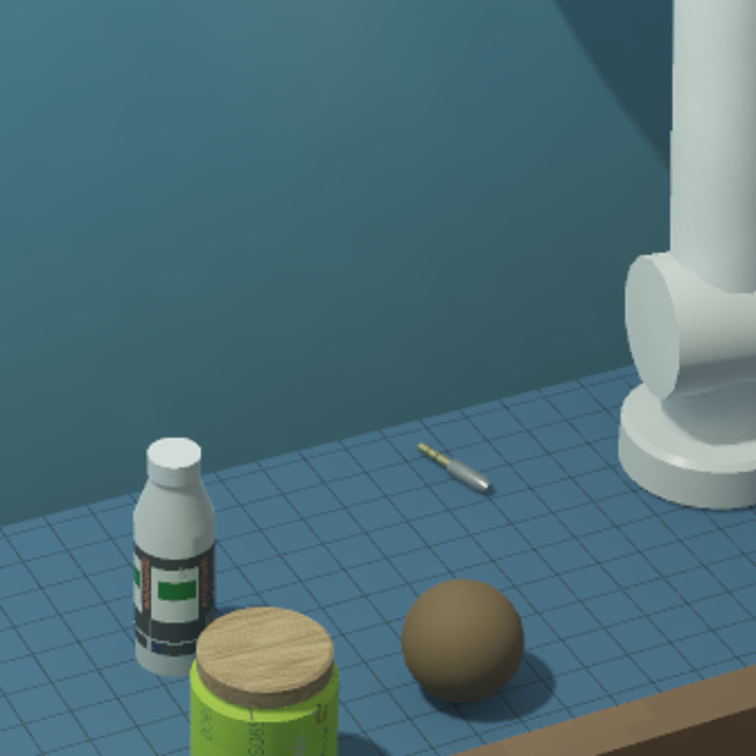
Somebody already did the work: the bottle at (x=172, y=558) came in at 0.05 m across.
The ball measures 0.07 m across.
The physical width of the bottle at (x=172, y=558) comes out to 0.05 m.
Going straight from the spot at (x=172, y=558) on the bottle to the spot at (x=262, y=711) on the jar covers 0.16 m.
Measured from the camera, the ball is 2.19 m away.
